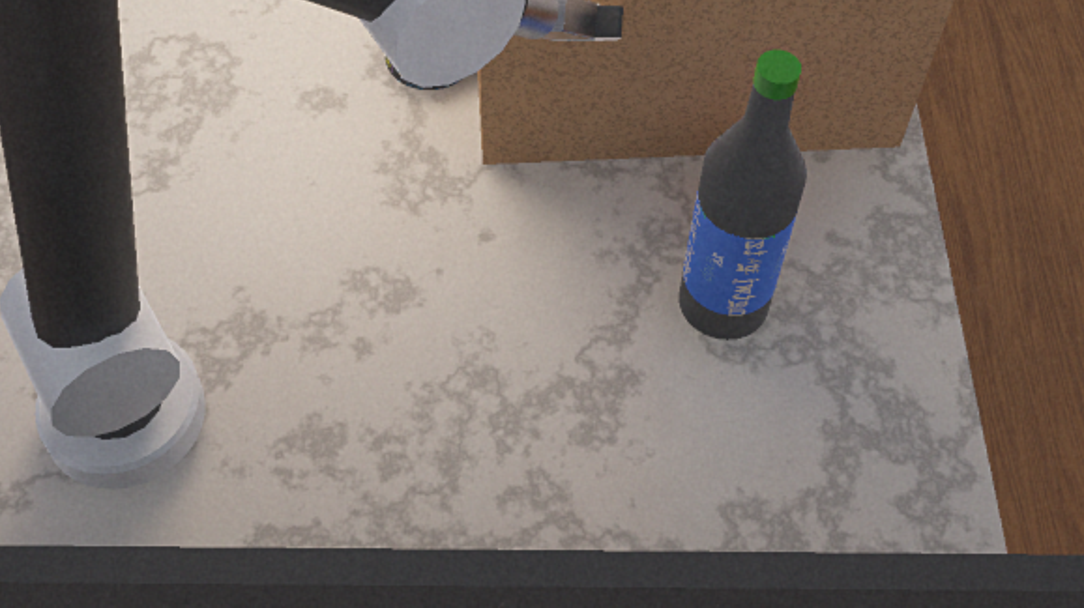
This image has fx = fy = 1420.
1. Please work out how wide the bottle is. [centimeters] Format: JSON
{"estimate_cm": 7.3}
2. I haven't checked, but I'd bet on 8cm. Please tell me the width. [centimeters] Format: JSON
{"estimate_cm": 7.3}
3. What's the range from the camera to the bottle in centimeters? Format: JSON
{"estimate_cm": 102.2}
